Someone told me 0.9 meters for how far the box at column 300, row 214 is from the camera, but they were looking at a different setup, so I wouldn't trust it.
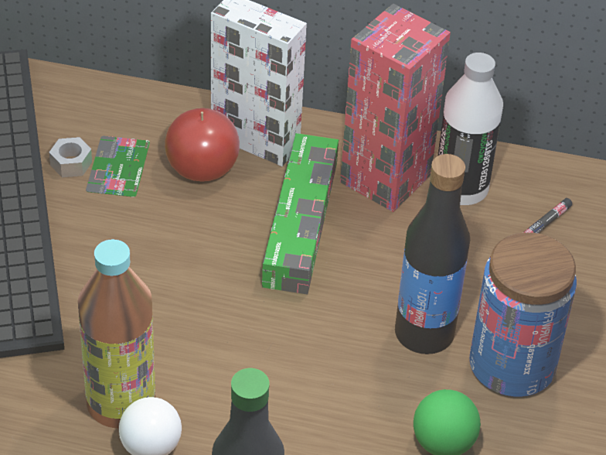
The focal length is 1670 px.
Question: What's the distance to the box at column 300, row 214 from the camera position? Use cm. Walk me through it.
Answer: Actual span ≈ 5.0 cm
Endpoints: (276, 208), (324, 219)
Span in pixels = √((324 − 276)² + (219 − 208)²) = 49 px
Distance = focal length × actual span / span in pixels = 1670 × 5.0 / 49 = 170.4 cm
